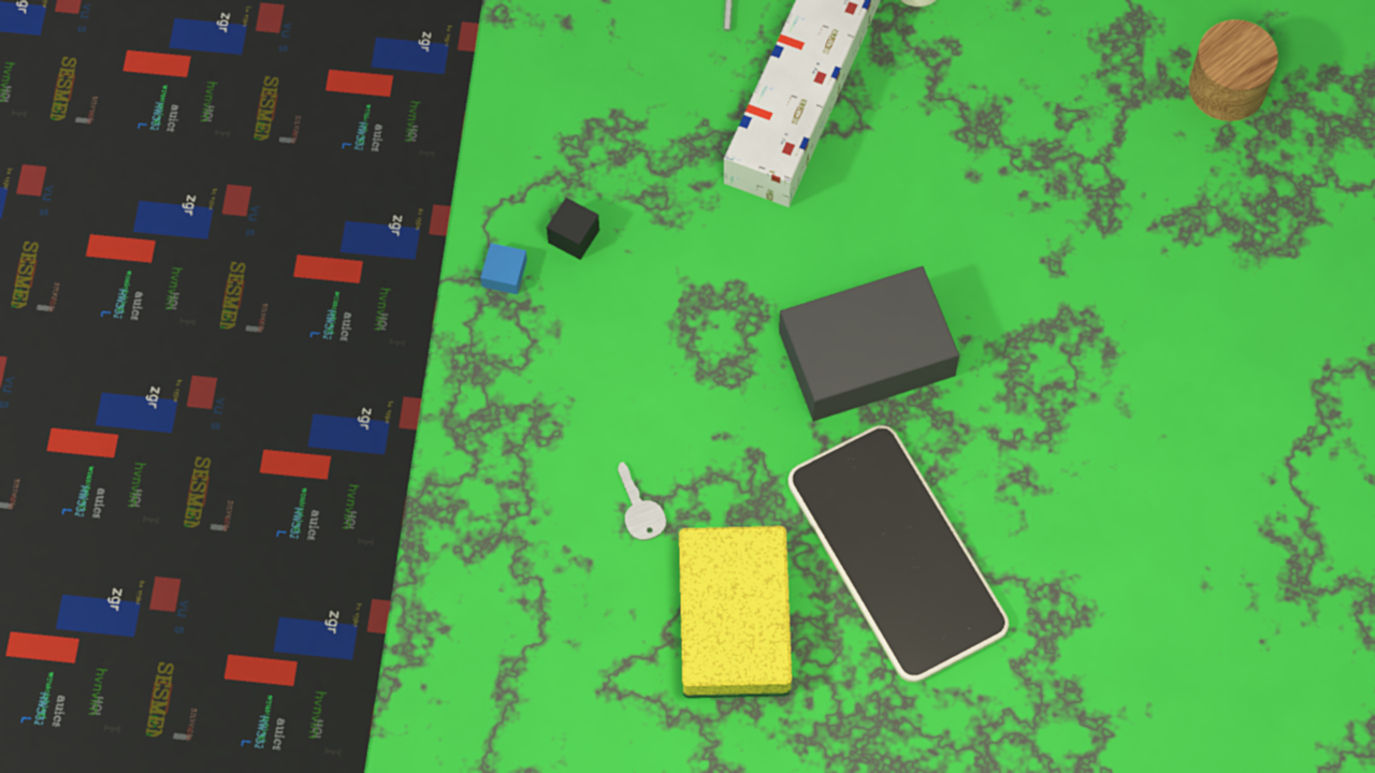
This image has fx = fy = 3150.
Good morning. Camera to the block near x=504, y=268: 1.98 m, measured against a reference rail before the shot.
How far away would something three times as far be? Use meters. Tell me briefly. Going by the figure you gave, it's 5.94 m.
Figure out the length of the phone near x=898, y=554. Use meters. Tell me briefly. It's 0.15 m long.
